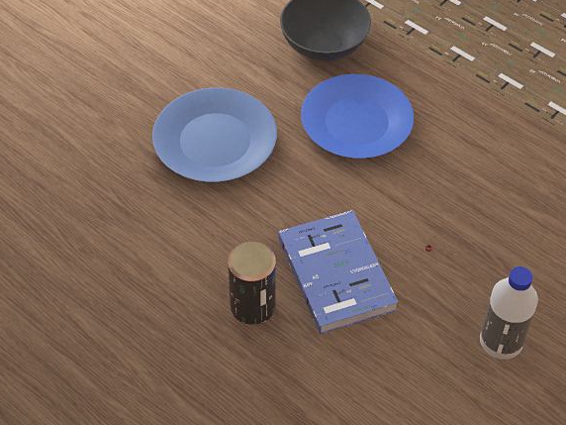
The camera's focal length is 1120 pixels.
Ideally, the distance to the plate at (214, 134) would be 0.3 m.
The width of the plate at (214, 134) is 0.2 m.
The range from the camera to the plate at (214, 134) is 1.8 m.
